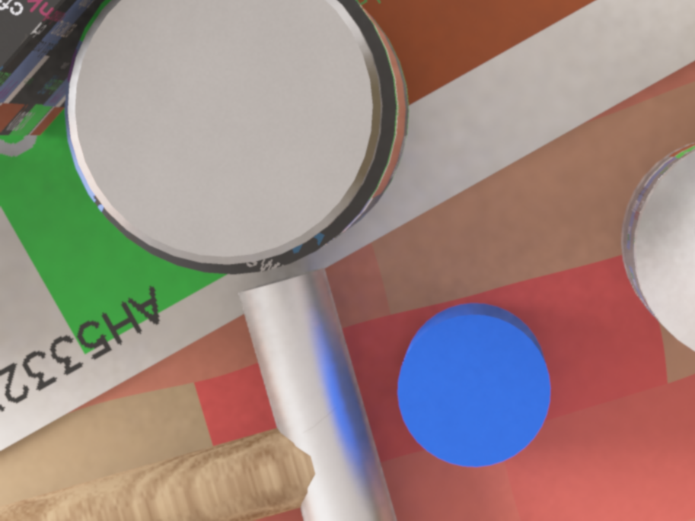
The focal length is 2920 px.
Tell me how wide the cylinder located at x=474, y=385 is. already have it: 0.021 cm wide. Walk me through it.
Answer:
0.021 cm can't be right, so I'll go by the picture.
Distance ≈ 83.3 cm
Endpoints: (400, 407), (545, 363)
Apparent size = √((545 - 400)² + (407 - 363)²) = 152 px
True size = distance × apparent size / focal length = 83.3 × 152 / 2920 = 4.3 cm
